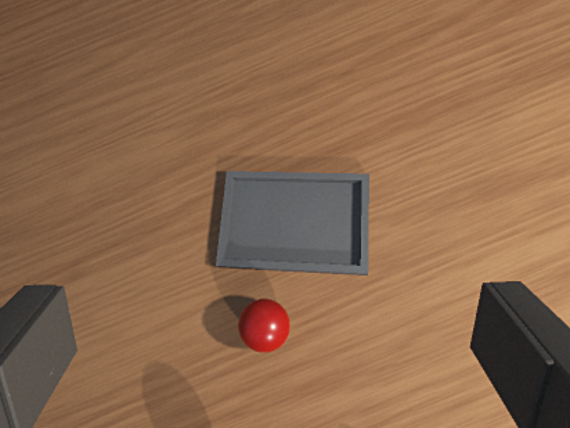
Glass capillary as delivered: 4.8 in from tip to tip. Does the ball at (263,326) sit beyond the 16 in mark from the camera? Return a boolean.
false
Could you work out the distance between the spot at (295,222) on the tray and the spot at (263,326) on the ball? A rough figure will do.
4 in
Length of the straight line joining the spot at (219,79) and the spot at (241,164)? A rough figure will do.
4 in
